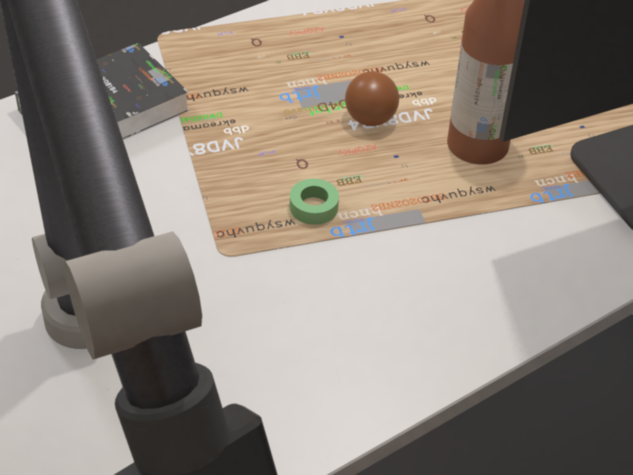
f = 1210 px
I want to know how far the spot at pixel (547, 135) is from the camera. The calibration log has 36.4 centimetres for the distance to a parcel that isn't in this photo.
149.4 centimetres
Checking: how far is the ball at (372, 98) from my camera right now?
144.7 centimetres
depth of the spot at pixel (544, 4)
115.5 centimetres
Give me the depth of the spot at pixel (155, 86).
148.8 centimetres
